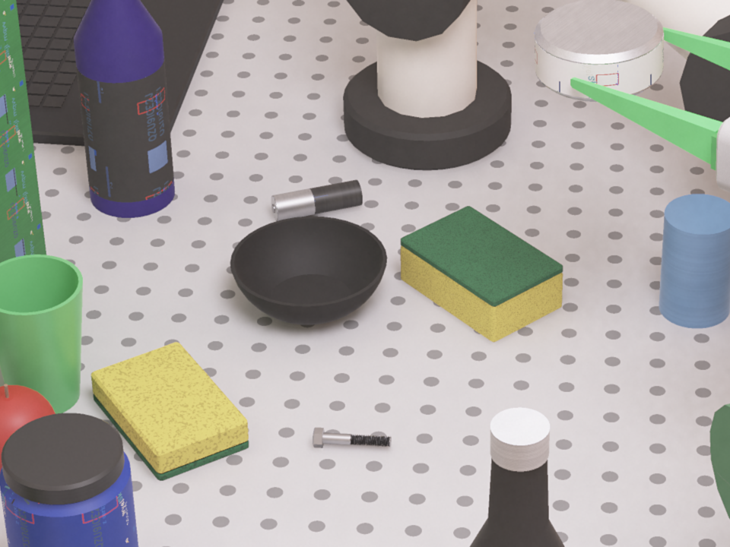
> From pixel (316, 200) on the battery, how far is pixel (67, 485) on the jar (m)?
0.5 m.
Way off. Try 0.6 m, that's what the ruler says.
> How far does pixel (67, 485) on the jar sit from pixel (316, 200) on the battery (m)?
0.6 m.
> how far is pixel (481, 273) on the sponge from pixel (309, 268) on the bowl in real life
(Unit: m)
0.17 m.
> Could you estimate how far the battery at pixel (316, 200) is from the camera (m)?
2.28 m.
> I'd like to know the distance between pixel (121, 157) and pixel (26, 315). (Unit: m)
0.32 m.
